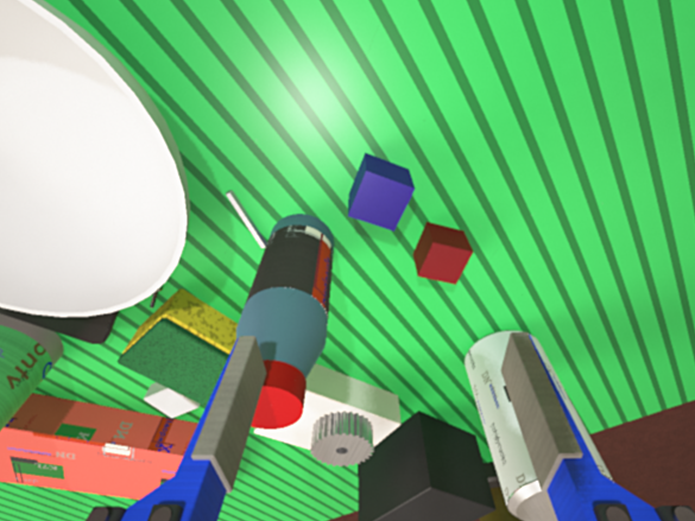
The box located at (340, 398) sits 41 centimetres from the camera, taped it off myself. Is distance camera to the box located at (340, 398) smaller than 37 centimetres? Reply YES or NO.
NO
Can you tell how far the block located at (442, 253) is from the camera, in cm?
29.8 centimetres
